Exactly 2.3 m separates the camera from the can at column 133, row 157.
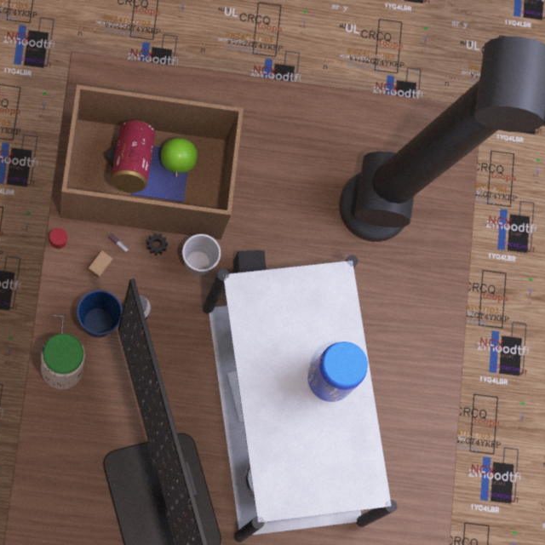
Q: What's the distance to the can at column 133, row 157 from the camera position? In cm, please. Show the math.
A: Depth ≈ 230.0 cm, as given
Answer: 230.0 cm
